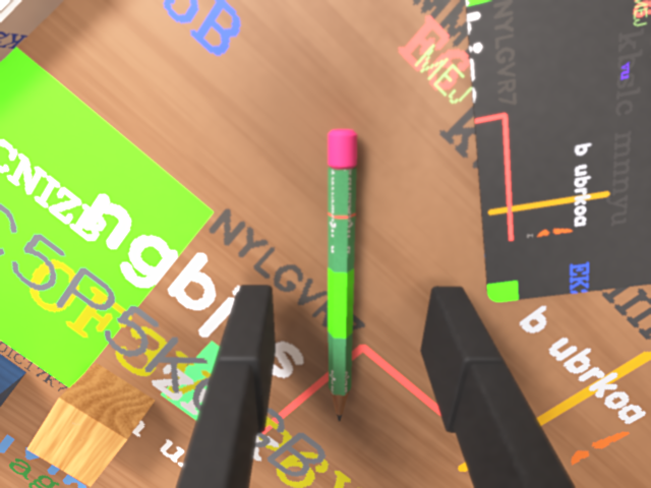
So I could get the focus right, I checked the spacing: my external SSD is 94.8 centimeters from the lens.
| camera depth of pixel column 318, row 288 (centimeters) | 11.8 |
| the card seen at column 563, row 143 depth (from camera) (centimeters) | 9.5 |
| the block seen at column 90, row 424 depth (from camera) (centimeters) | 12.6 |
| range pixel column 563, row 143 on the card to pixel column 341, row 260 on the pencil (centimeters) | 6.1 |
